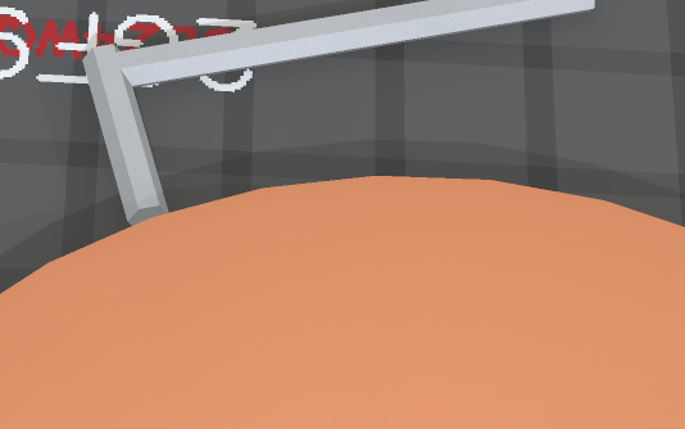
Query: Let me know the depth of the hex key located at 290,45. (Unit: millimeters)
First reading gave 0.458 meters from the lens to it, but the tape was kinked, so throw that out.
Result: 546mm
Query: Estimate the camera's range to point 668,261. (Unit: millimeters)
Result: 518mm
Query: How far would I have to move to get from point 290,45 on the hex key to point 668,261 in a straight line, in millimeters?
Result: 76mm
